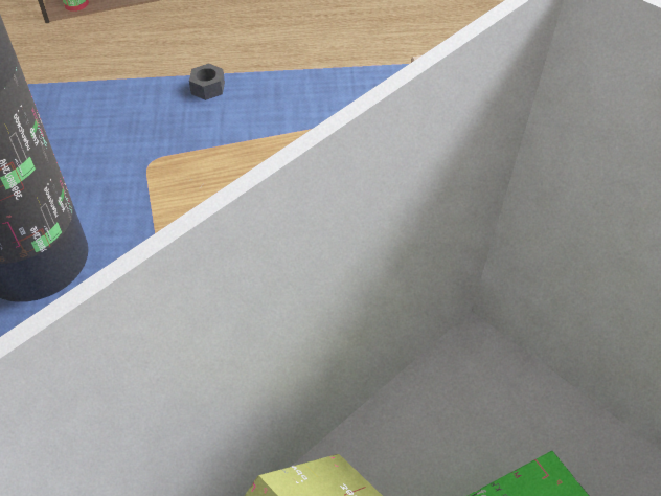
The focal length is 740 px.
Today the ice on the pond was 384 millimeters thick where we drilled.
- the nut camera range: 581 millimeters
